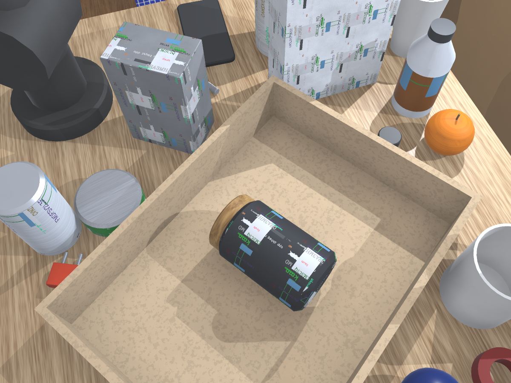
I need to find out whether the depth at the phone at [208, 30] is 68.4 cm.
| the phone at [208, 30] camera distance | 76.7 cm. |
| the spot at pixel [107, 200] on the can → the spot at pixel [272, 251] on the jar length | 22.6 cm. |
